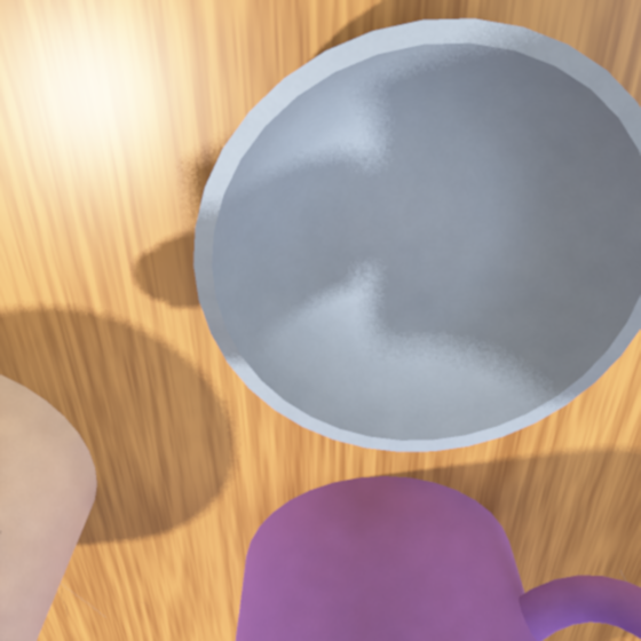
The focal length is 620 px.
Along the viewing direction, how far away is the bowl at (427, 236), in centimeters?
11.9 cm
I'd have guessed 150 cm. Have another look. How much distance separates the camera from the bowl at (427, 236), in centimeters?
11.9 cm
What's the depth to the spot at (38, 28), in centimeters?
10.4 cm
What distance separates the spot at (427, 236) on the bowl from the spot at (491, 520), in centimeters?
8.5 cm
